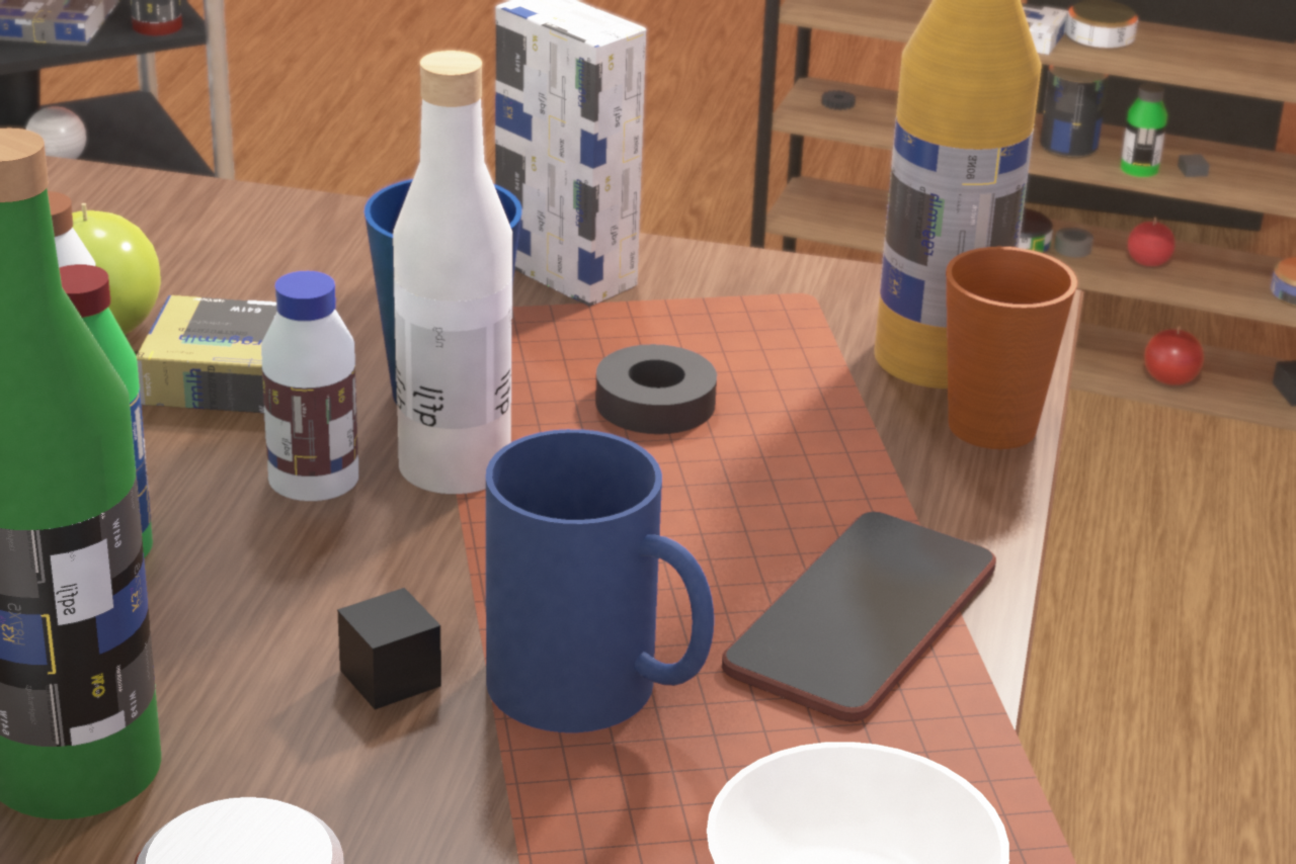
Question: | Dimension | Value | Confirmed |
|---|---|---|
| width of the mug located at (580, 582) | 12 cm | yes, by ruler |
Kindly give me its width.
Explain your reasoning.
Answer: Physical span = 12.0 cm (given)
No estimate is needed, so the answer is 12.0 cm.
